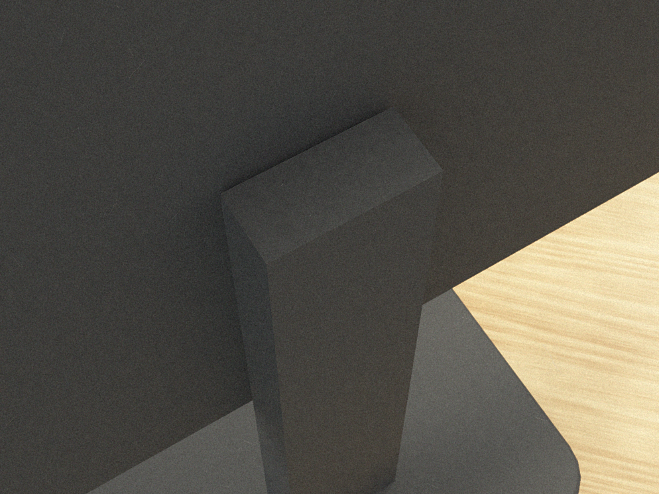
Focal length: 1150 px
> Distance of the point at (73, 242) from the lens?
0.288 meters.
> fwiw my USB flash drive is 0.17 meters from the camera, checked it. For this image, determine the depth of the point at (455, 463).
0.549 meters.
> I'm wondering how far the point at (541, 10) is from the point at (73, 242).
0.146 meters.
